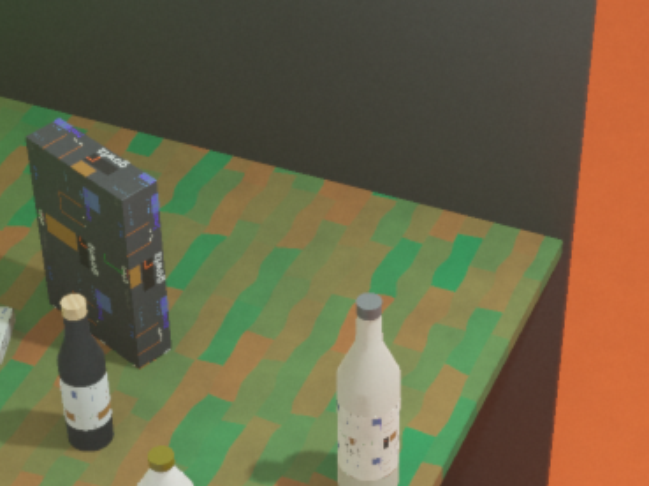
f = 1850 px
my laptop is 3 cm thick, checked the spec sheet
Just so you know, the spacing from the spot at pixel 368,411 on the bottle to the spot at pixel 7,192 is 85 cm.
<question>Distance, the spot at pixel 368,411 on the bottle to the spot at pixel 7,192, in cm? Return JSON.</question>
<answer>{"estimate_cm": 85}</answer>
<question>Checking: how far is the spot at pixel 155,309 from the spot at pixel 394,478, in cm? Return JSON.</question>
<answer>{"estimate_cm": 41}</answer>
